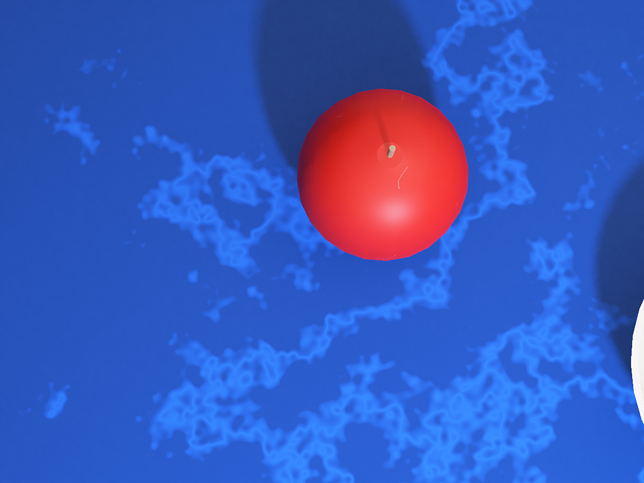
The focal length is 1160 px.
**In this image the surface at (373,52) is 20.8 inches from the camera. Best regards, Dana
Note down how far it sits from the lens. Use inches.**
20.8 inches.

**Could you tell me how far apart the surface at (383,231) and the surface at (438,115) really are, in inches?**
I get 2.1 inches.

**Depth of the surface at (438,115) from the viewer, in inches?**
18.4 inches.

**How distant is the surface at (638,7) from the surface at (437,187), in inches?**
Straight line: 6.1 inches.

